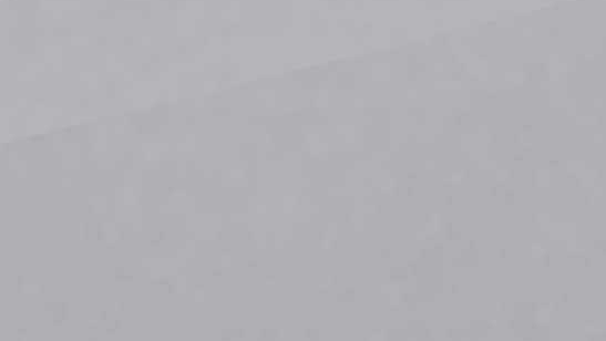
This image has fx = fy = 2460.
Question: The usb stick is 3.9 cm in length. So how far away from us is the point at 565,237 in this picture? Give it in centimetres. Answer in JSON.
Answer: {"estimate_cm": 15.6}

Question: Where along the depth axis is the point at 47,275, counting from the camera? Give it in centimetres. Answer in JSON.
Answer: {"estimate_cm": 14.2}

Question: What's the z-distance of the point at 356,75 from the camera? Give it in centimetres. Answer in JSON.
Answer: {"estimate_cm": 13.7}

